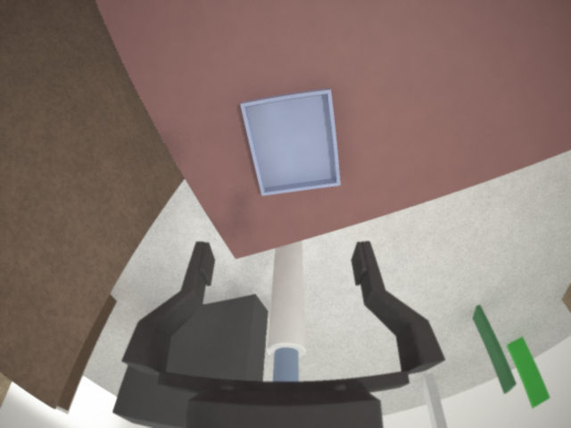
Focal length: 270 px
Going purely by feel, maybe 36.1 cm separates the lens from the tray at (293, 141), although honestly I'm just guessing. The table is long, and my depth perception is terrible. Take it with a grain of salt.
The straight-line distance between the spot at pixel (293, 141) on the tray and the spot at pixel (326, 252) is 101.9 cm.
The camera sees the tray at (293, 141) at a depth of 32 cm.
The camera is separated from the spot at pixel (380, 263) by 132.2 cm.
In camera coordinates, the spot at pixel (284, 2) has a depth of 23.1 cm.
